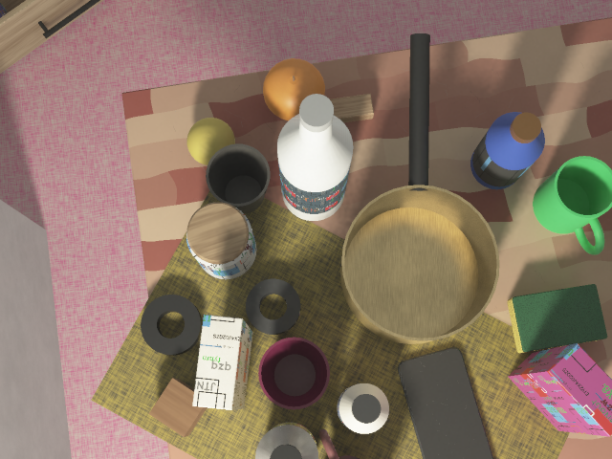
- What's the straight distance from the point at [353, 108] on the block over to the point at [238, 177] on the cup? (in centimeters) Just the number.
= 16
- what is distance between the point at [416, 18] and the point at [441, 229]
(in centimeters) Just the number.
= 92.5
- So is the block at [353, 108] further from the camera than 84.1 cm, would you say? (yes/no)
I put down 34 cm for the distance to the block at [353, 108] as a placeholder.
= Yes.
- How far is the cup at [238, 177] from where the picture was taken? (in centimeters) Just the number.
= 107.9
